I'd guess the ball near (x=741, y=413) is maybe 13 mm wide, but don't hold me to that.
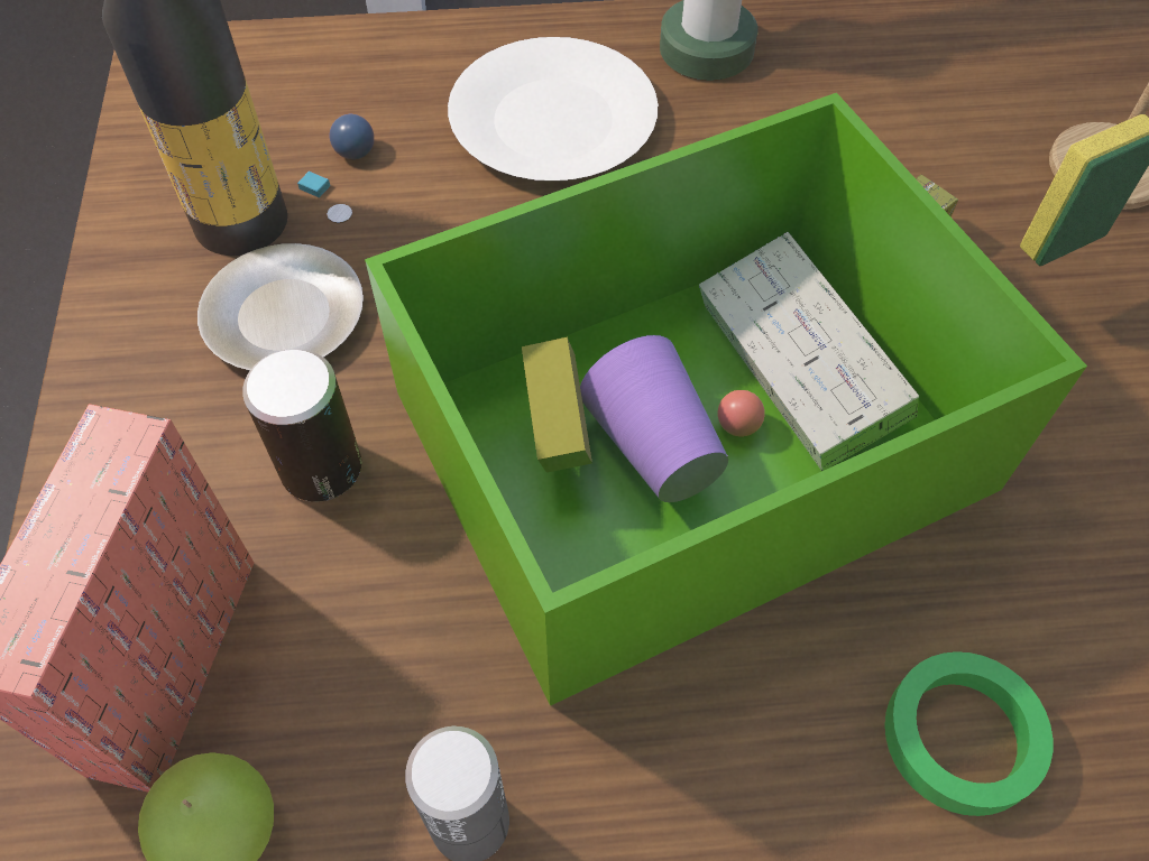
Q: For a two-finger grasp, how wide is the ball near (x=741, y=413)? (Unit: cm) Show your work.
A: Distance ≈ 86.0 cm
Opposite edges: (718, 413), (764, 413)
Apparent size = 764 - 718 = 46 px
Focal length ≈ 1070 px
True size = distance × apparent size / focal length = 86.0 × 46 / 1070 = 3.7 cm
